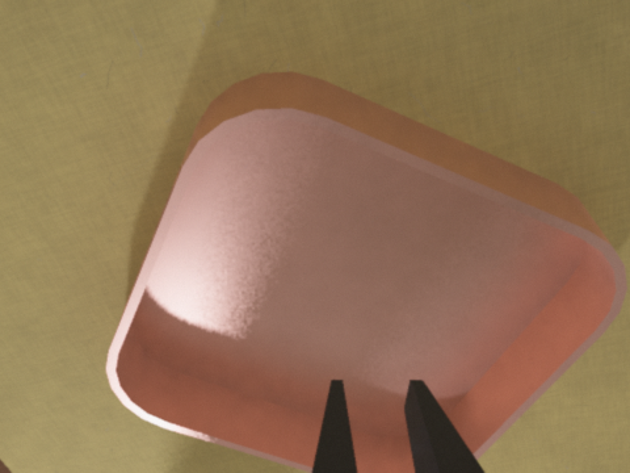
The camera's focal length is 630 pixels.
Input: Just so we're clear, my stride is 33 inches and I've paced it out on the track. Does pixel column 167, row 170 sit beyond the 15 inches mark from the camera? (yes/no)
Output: no
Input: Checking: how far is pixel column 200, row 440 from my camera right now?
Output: 14 inches
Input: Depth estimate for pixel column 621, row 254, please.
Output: 11 inches
